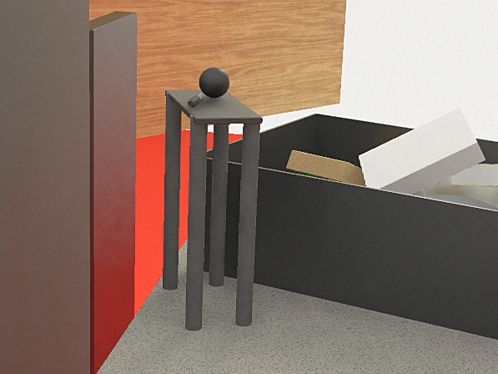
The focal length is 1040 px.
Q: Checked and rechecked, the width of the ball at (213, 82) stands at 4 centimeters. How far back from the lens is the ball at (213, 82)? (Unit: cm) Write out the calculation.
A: Real size ≈ 4.0 cm (as stated)
Edge pixels: (198, 82), (228, 82)
Size in pixels = 228 - 198 = 30 px
Depth = focal length × real size / size in pixels = 1040 × 4.0 / 30 = 138.7 cm
